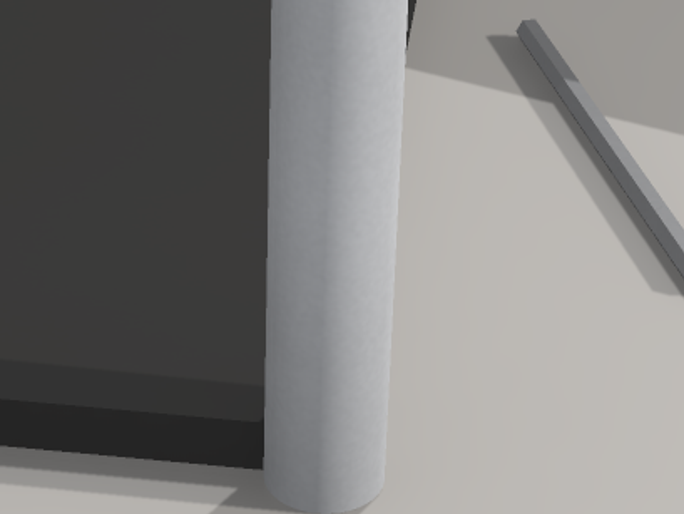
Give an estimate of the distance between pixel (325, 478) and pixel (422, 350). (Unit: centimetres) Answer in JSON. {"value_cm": 3.4}
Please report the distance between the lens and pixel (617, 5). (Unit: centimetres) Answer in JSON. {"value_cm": 35.1}
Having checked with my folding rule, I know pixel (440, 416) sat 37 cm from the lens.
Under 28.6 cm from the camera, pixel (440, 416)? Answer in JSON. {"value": false}
